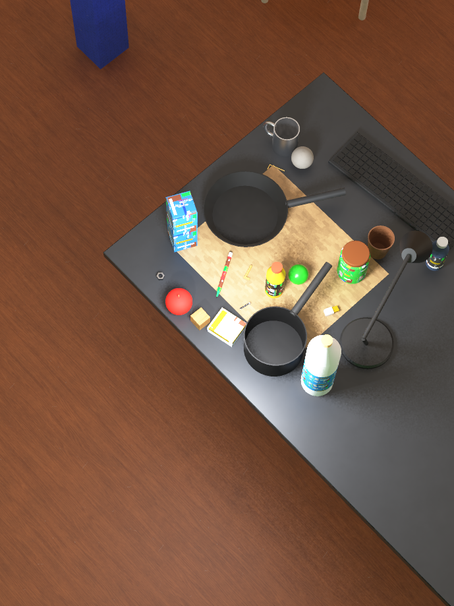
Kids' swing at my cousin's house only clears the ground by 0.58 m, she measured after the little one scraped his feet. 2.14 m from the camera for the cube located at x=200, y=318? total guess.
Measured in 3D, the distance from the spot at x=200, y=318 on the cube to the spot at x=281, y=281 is 0.24 m.
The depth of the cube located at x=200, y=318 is 3.78 m.
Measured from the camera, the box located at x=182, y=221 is 3.73 m away.
